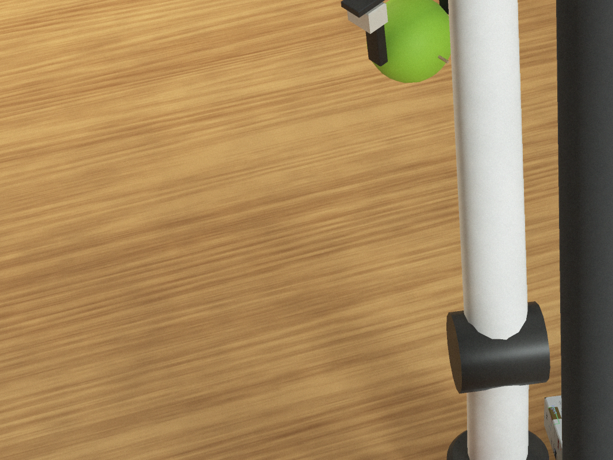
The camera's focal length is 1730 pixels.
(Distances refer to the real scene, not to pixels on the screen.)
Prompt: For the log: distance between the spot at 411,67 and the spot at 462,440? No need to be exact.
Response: About 31 centimetres

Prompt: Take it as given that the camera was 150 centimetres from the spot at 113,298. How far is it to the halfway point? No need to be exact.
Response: 75 centimetres

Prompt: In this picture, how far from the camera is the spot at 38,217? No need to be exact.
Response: About 161 centimetres

